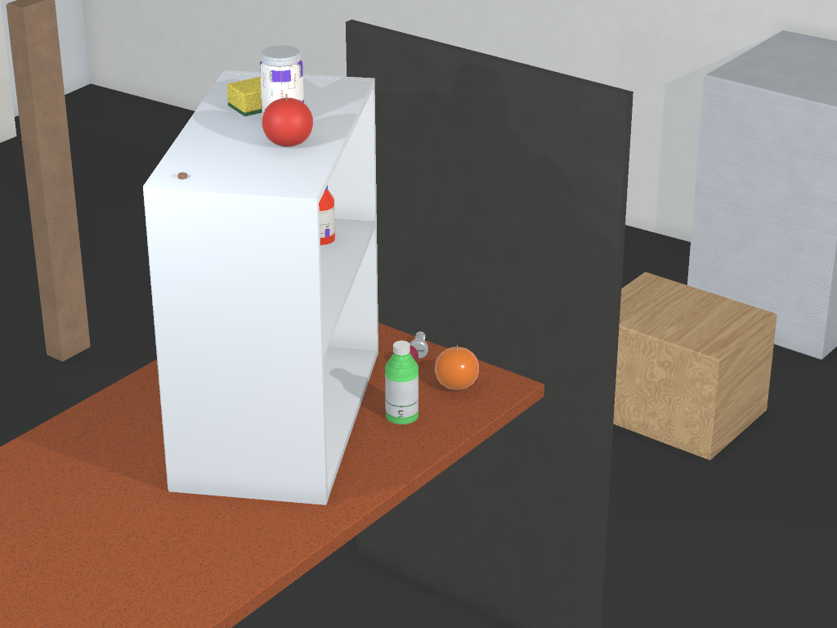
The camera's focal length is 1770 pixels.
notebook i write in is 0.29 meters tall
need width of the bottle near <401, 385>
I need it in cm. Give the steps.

Distance ≈ 319.7 cm
Edges: (385, 382), (418, 382)
Size in pixels = 418 − 385 = 33 px
True size = distance × size in pixels ÷ focal length = 319.7 × 33 ÷ 1770 = 6.0 cm
